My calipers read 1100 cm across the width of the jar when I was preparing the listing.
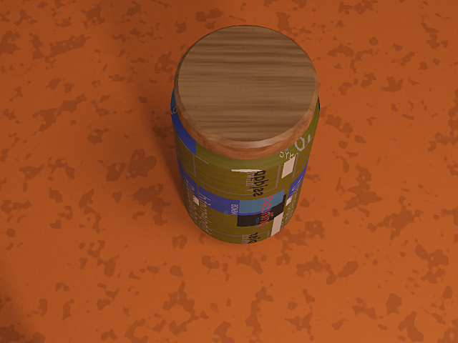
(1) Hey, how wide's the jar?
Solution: Roughly 6.4 cm. The 1100 cm figure must have the wrong number or unit.
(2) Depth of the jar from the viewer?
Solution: It's about 29.2 cm away.
